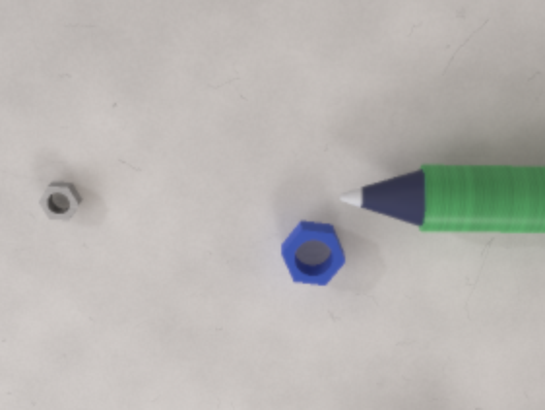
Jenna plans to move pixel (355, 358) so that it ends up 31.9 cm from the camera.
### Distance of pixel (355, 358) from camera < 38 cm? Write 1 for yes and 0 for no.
1

